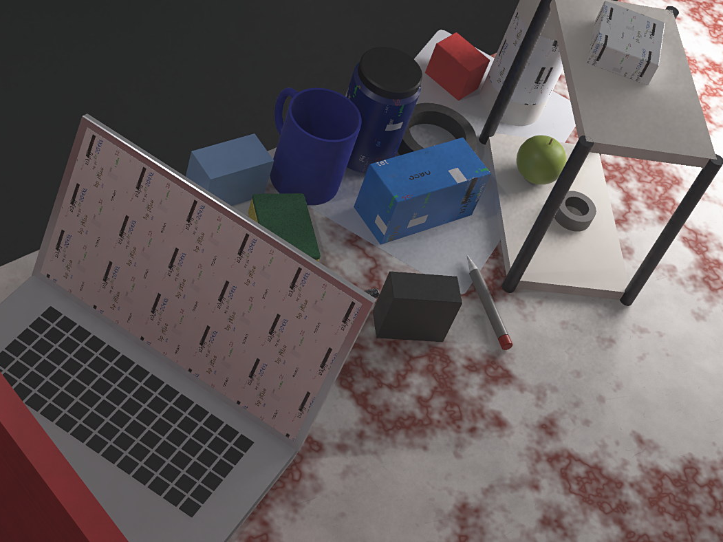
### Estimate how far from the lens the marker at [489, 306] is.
~164 centimeters

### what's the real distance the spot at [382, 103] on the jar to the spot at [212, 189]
~23 centimeters

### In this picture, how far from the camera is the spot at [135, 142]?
~275 centimeters

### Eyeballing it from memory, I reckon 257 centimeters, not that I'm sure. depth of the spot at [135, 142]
~275 centimeters

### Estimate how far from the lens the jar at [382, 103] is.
~165 centimeters

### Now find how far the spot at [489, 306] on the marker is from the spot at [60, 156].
~129 centimeters

